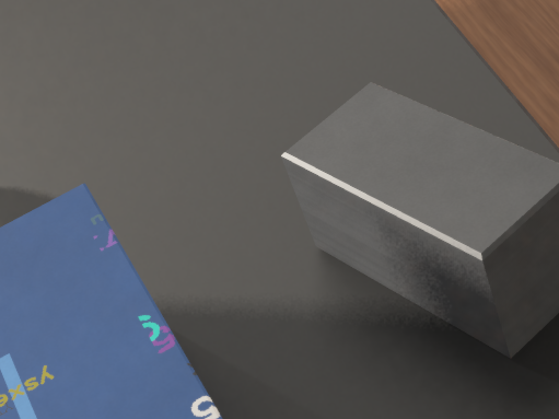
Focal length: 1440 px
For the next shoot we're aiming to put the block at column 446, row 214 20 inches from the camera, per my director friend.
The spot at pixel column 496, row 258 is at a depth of 16.1 inches.
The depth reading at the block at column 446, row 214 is 16.6 inches.
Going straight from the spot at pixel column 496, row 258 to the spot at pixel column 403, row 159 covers 2 inches.
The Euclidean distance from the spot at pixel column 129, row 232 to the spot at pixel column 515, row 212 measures 6.6 inches.
